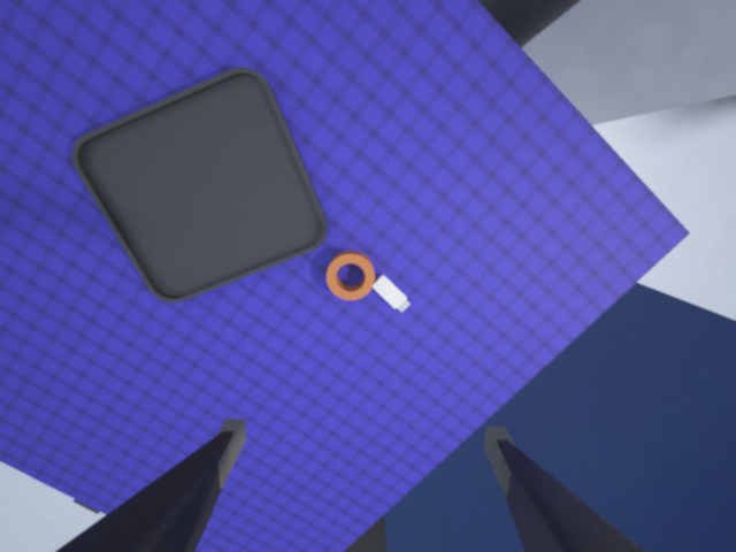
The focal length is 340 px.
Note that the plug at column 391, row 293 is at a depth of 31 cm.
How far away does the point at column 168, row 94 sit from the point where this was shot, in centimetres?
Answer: 26.5
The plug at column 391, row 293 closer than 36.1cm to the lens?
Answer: Yes.
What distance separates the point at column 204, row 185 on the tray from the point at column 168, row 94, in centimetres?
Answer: 7.2
